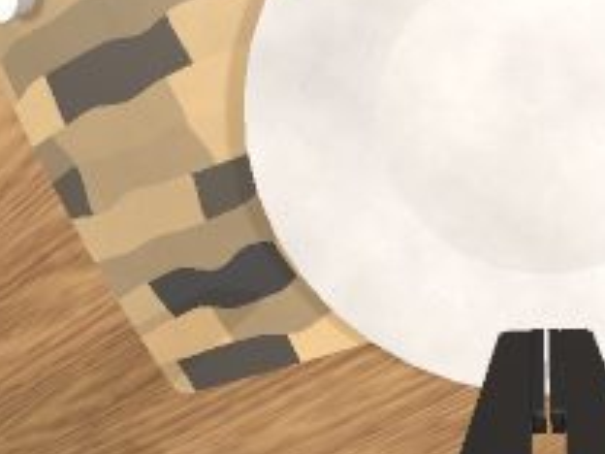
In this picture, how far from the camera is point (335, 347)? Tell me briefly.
Approximately 37.7 centimeters.
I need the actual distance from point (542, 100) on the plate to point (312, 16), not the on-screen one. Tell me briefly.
Straight line: 9.3 centimeters.
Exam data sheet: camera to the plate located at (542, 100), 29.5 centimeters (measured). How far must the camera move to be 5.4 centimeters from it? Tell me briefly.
Going by the figure you gave, it's 24.1 centimeters.
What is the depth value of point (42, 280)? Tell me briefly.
41.4 centimeters.
